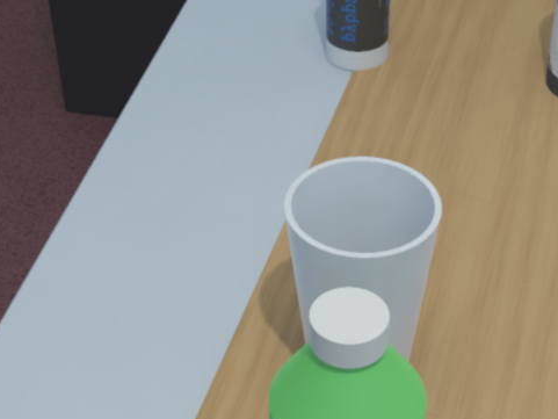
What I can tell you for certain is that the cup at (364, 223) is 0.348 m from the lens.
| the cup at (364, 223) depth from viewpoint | 0.348 m |
